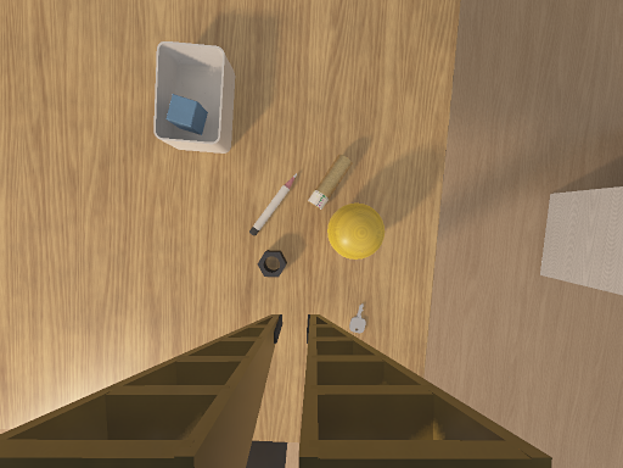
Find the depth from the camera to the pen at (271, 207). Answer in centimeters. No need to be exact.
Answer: approximately 30 cm
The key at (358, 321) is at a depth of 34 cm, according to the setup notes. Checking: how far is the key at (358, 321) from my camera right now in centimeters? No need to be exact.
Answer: 34 cm
